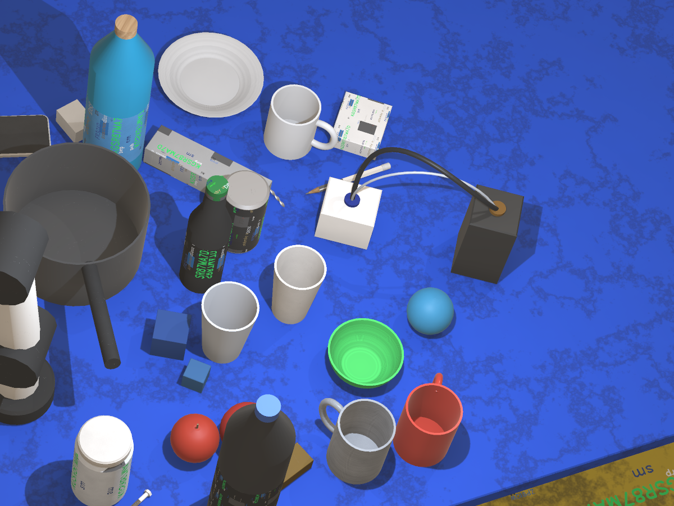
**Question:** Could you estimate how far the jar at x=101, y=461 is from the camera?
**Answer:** 2.57 m

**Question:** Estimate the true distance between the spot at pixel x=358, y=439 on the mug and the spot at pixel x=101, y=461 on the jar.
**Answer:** 0.39 m

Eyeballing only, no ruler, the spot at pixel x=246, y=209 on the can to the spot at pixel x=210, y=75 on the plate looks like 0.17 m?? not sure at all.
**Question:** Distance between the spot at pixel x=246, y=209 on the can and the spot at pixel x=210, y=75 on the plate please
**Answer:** 0.34 m

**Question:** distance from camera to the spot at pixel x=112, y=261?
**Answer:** 2.76 m

